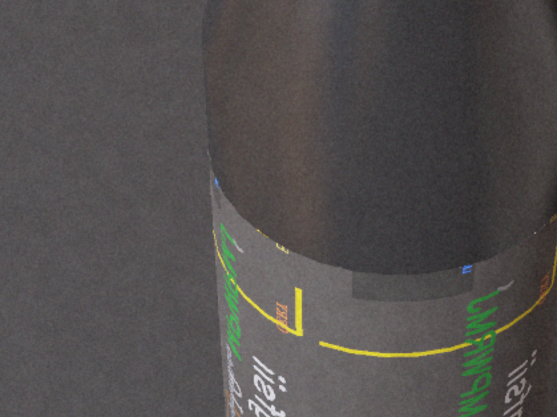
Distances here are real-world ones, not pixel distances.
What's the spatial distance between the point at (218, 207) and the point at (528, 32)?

2.5 in

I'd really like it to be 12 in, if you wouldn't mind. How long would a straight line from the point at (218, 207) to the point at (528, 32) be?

2.5 in

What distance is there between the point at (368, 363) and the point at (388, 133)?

1.9 in

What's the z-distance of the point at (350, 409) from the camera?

11.4 in

